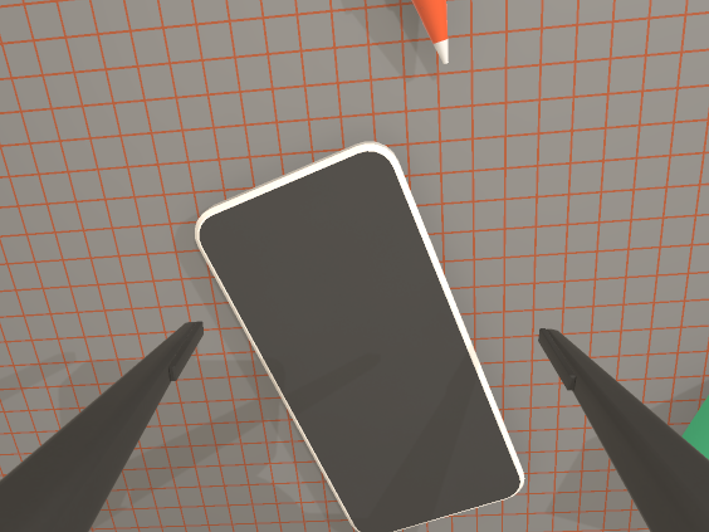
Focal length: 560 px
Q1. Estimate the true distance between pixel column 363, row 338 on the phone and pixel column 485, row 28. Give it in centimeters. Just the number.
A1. 10.7

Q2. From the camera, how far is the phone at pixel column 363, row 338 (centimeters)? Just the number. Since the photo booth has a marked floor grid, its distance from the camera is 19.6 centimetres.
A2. 19.6

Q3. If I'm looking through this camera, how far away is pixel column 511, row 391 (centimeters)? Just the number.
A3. 21.2

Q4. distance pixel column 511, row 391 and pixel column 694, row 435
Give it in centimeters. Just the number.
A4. 6.9

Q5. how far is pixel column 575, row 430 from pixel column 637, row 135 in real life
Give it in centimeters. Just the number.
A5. 11.2

